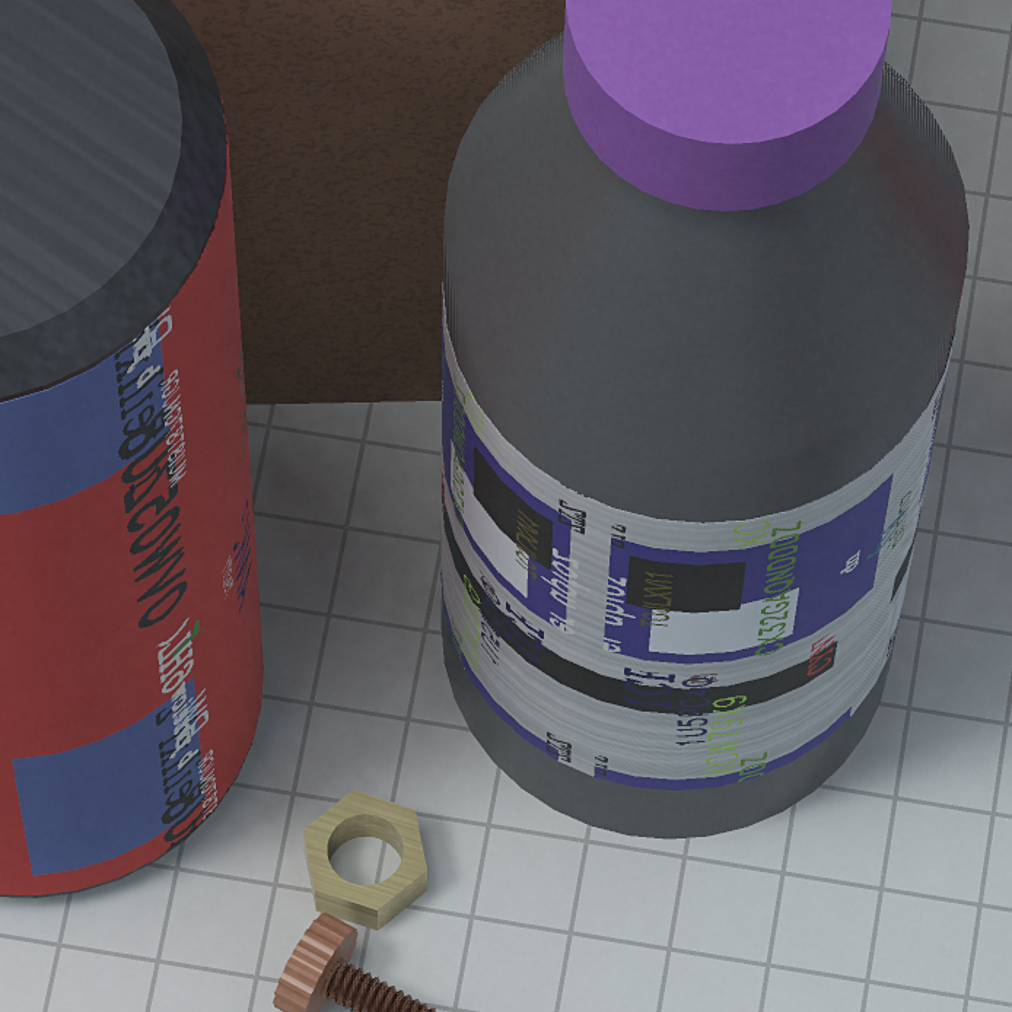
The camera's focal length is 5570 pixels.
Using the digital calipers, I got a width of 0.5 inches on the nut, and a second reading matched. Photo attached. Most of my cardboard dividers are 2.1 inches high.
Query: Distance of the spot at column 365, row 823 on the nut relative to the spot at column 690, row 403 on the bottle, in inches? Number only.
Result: 4.1
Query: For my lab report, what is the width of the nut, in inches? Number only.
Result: 0.5
